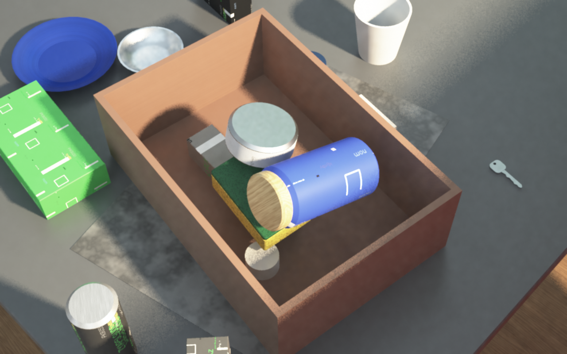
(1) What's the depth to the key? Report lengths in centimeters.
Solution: 106.4
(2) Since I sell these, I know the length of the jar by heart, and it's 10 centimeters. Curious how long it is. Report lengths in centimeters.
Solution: 10
